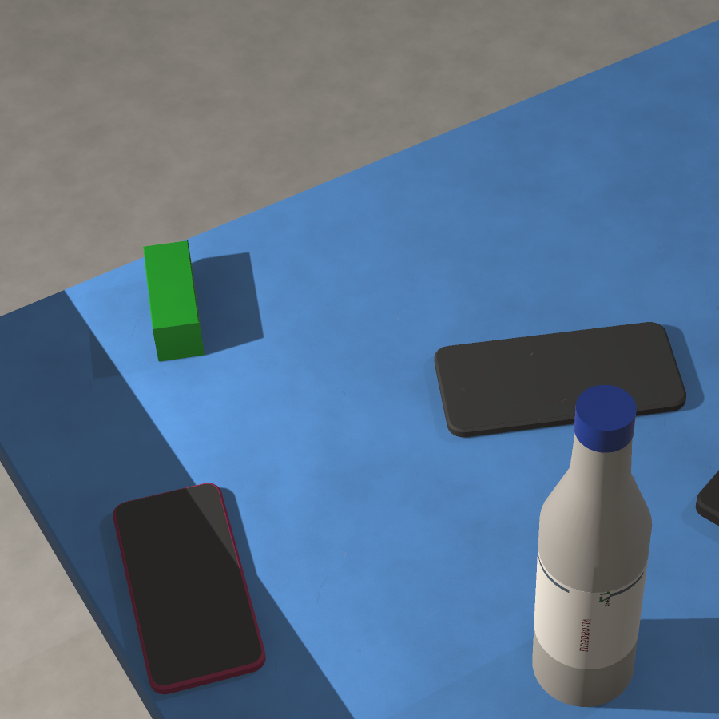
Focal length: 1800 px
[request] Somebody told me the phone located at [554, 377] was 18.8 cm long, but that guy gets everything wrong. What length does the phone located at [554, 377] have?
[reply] 16 cm, roughly.
